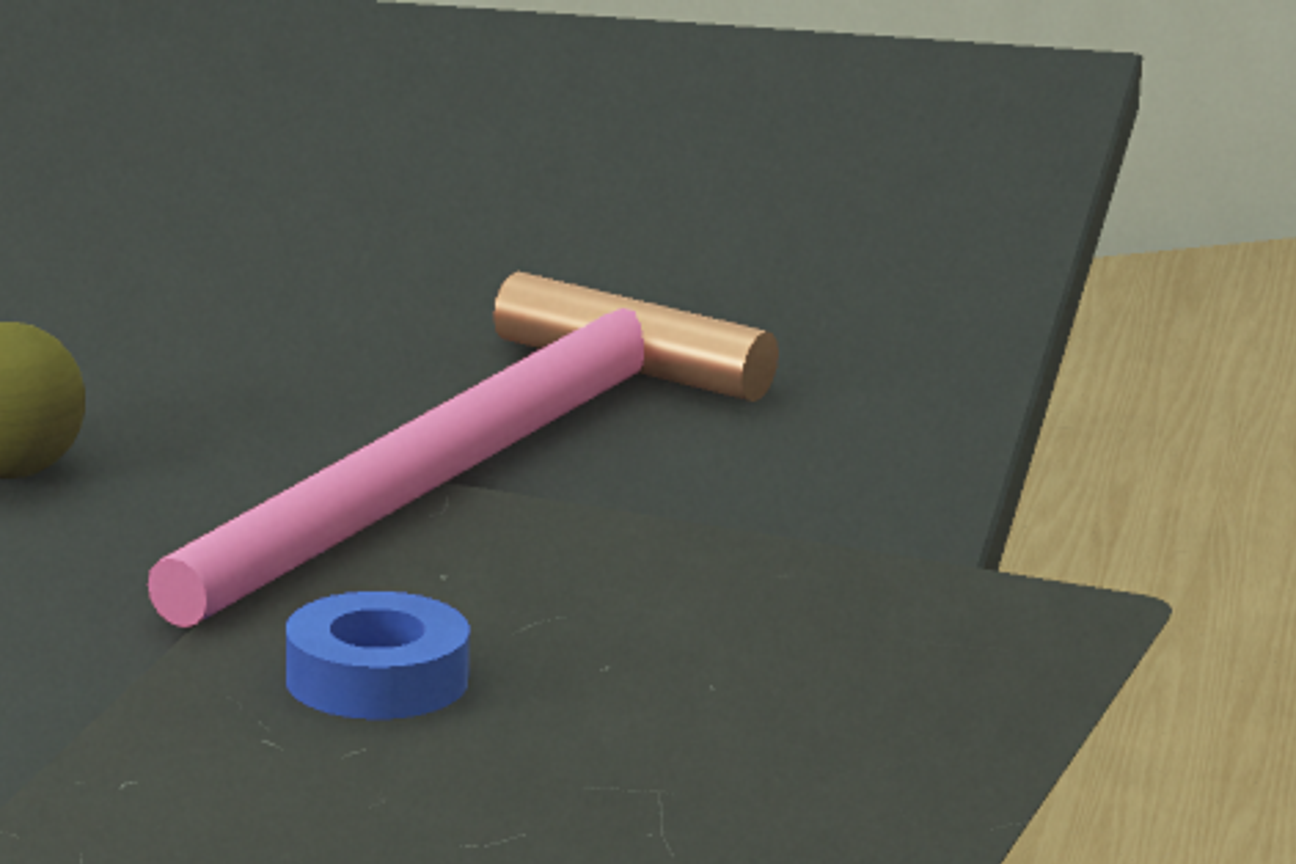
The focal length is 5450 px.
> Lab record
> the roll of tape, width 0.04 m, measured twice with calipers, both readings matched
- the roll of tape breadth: 0.04 m
